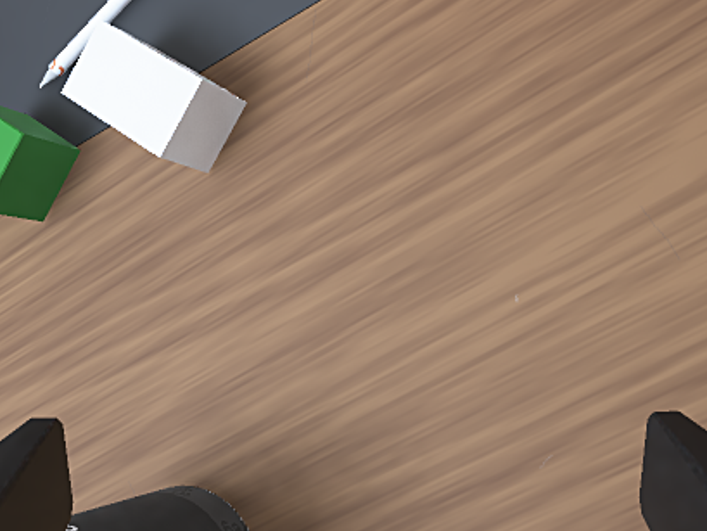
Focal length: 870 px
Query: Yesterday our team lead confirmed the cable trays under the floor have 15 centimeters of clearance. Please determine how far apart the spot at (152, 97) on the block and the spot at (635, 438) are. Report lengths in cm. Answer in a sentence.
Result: The Euclidean distance from the spot at (152, 97) on the block to the spot at (635, 438) measures 24 centimeters.
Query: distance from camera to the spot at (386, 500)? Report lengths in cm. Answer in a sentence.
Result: The spot at (386, 500) has a depth from the camera of 36 centimeters.
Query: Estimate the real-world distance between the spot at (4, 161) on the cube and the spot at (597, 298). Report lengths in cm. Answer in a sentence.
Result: The vector from the spot at (4, 161) on the cube to the spot at (597, 298) has a length of 27 centimeters.
